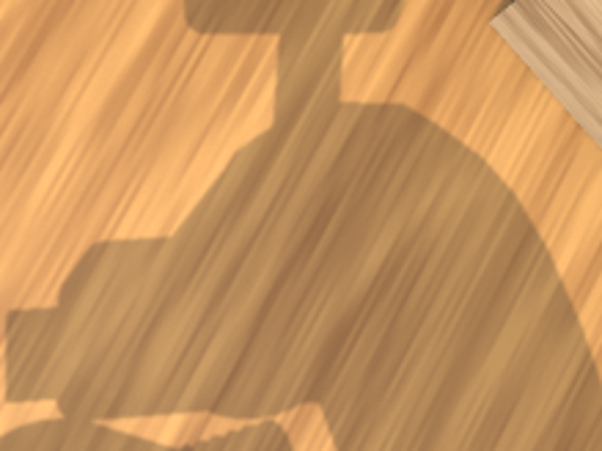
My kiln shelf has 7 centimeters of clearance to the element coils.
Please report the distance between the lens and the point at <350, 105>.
About 21.3 centimeters
